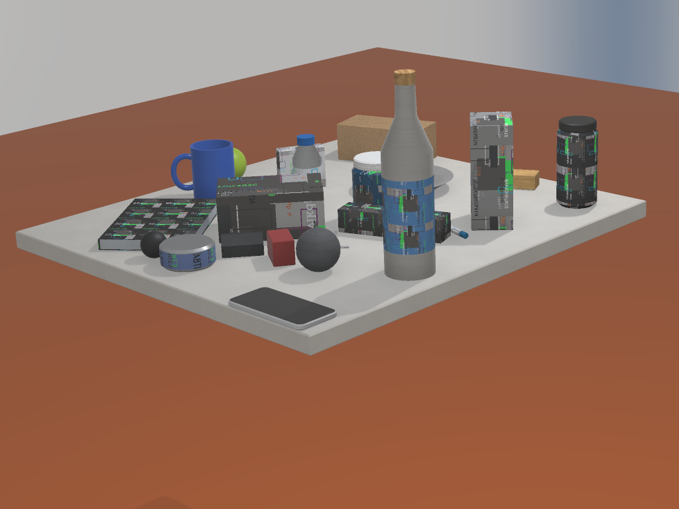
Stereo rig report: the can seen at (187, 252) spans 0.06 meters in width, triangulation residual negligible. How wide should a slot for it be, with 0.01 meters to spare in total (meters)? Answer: That would be 0.07 meters.
